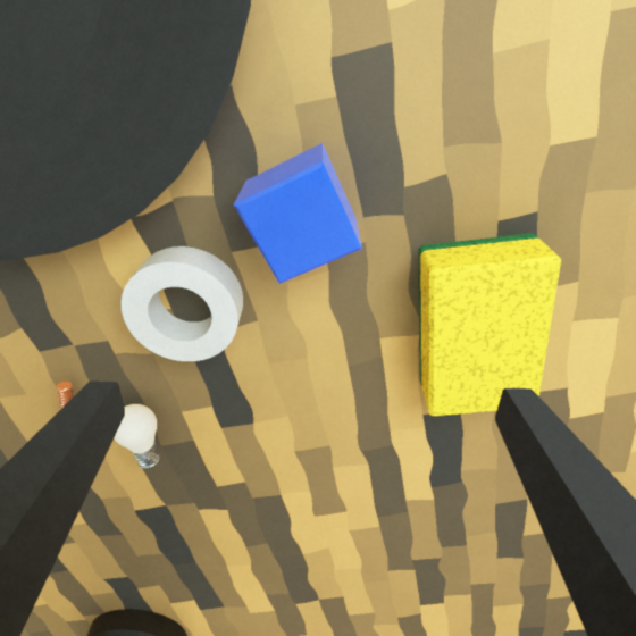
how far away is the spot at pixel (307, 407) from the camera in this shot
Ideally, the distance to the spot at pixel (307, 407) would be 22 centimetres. Around 28.8 centimetres
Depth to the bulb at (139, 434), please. Around 26.9 centimetres
